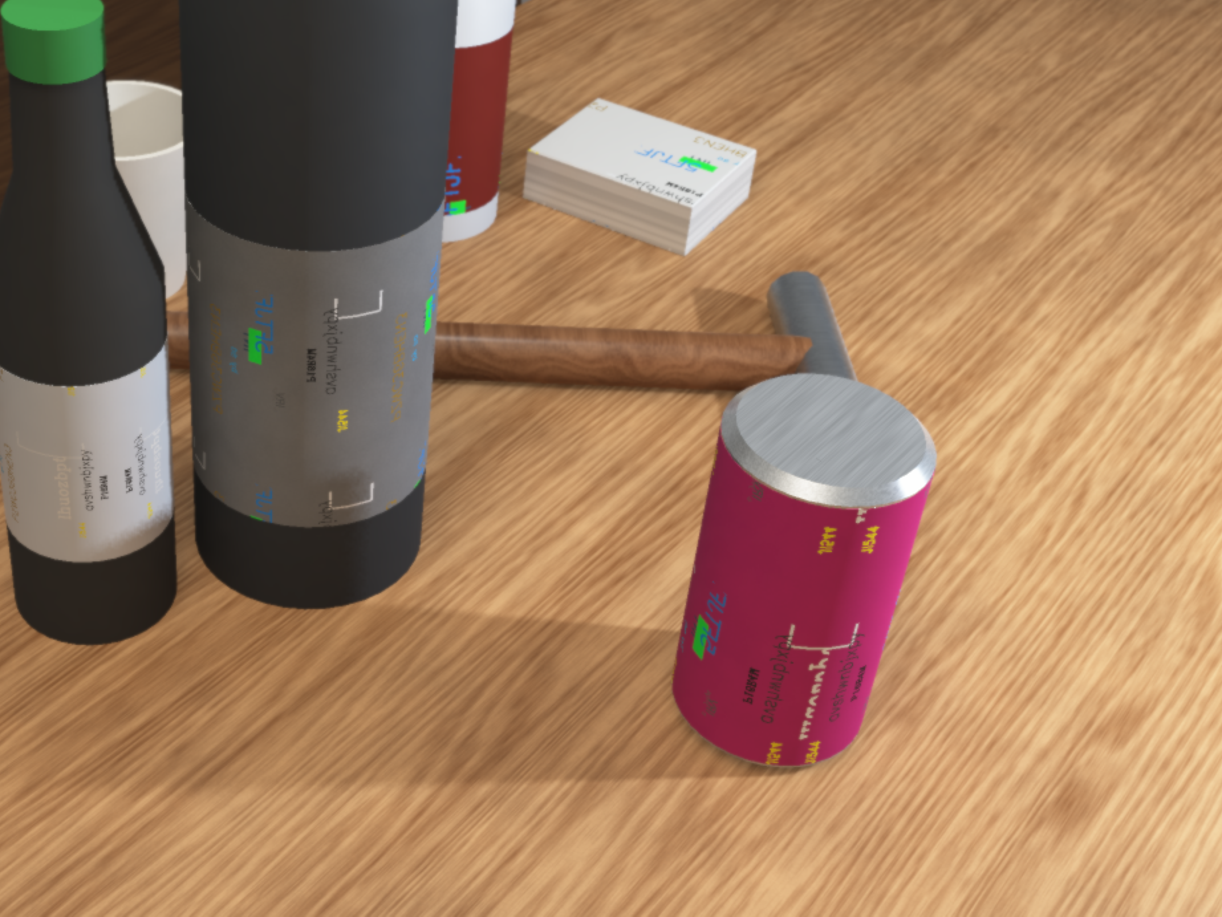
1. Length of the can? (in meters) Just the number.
0.132
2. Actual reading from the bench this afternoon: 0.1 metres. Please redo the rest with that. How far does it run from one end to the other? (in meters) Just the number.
0.1
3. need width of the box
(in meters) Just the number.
0.077
